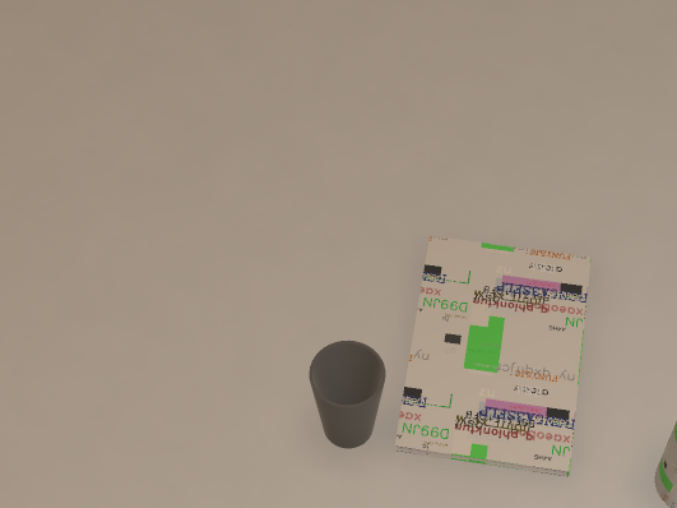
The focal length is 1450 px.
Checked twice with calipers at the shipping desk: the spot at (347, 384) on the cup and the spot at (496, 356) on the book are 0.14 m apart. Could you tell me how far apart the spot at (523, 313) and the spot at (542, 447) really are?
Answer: 0.13 m
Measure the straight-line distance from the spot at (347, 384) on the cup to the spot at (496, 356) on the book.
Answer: 0.14 m
